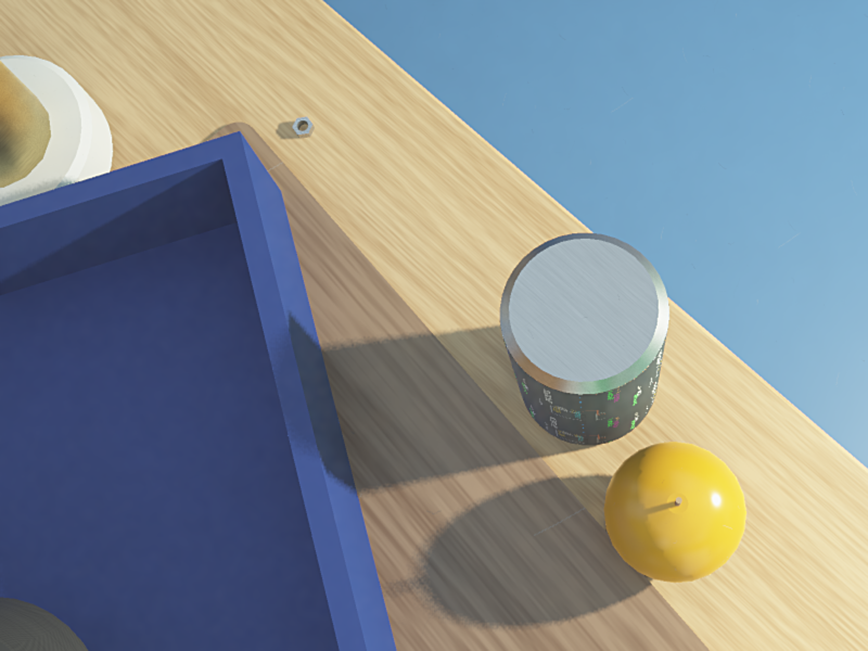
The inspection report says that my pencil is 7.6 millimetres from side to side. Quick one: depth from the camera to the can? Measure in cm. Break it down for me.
True size ≈ 6.4 cm
Edges: (500, 324), (662, 351)
Size in pixels = √((662 − 500)² + (351 − 324)²) = 164 px
Focal length ≈ 1230 px
Distance from the camera = focal length × true size / size in pixels = 1230 × 6.4 / 164 = 48.0 cm
